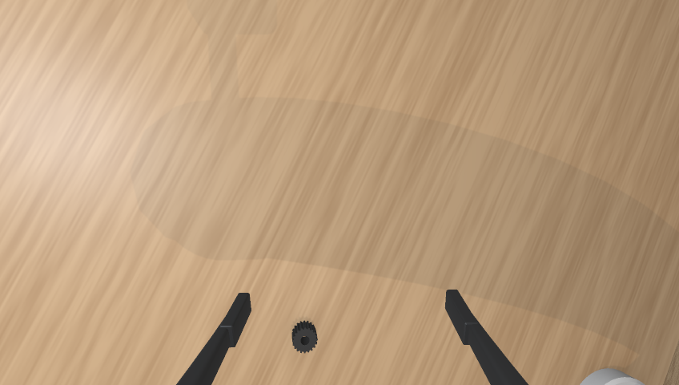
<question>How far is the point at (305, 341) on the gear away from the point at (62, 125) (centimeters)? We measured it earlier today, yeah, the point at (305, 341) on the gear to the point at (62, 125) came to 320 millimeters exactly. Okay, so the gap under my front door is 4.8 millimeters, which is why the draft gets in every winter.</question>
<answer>32 cm</answer>
